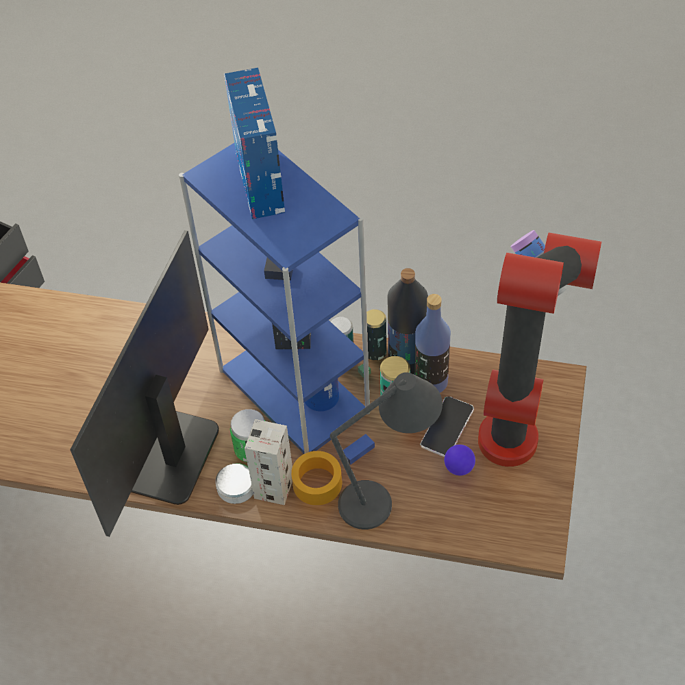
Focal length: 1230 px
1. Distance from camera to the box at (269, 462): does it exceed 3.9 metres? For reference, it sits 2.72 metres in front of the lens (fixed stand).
no
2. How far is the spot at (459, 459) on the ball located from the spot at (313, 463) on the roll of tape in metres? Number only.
0.35
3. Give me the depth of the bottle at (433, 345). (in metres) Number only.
2.87
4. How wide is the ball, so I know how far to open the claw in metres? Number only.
0.07
